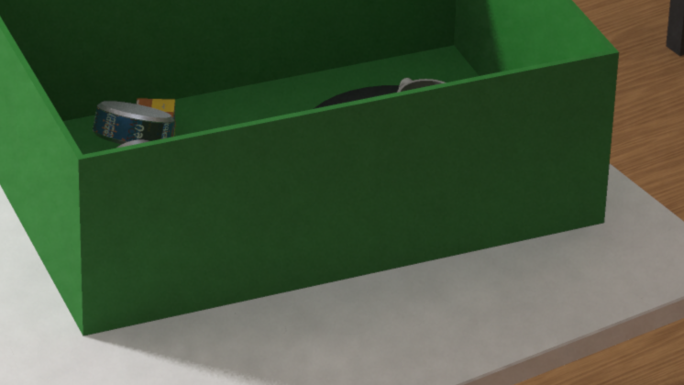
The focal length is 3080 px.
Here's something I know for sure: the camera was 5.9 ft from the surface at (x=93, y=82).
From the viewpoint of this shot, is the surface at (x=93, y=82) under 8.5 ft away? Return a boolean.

true

